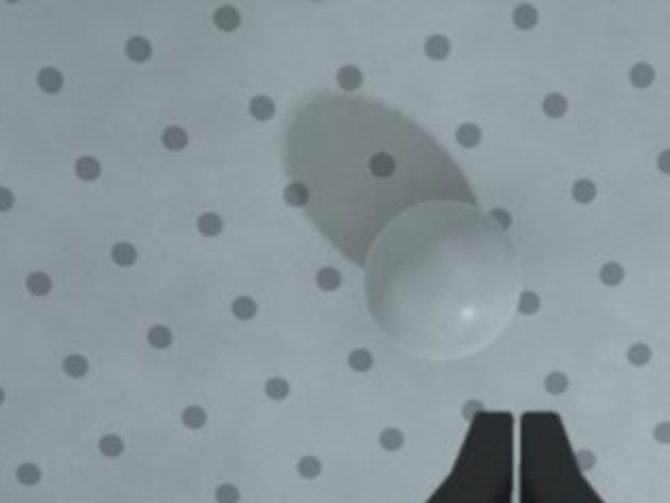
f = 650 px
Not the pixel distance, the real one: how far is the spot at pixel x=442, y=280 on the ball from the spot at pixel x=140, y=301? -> Approx. 141 millimetres.
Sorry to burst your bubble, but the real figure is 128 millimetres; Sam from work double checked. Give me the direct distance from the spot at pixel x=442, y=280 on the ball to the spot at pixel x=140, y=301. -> 128 millimetres.
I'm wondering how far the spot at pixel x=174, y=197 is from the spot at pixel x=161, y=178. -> Approx. 8 millimetres.
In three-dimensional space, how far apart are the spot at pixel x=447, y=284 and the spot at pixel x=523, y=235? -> Approx. 56 millimetres.
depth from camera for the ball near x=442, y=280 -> Approx. 190 millimetres.
